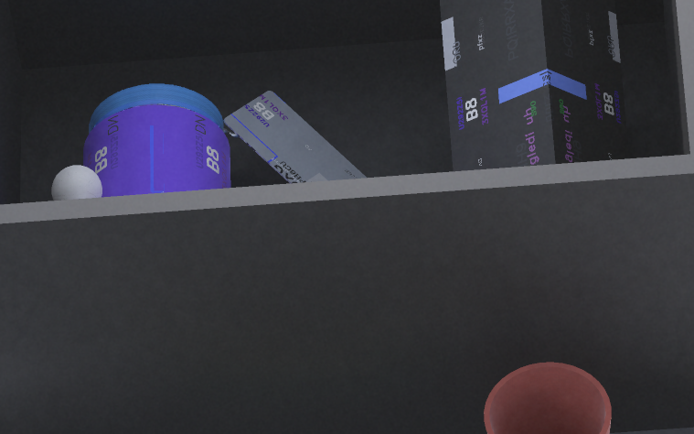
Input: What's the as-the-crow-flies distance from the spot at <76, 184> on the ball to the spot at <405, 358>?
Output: Straight line: 0.22 m.
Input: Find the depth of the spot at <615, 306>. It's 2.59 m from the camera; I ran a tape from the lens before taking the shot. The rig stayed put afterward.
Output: The depth is 2.59 m.
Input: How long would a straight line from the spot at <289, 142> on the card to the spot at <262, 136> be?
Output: It comes to 0.02 m.
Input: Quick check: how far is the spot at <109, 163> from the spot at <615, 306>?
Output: 0.31 m
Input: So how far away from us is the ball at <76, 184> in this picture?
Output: Depth: 2.69 m.
